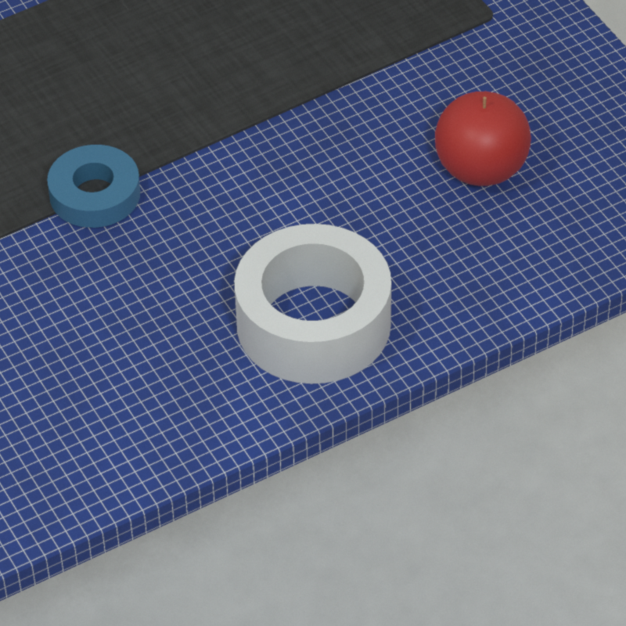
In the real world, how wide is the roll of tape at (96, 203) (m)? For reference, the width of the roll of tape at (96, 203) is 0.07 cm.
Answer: It looks closer to 0.07 meters, so I'd double-check that 0.07 cm.
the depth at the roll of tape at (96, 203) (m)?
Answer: ~2.08 meters.
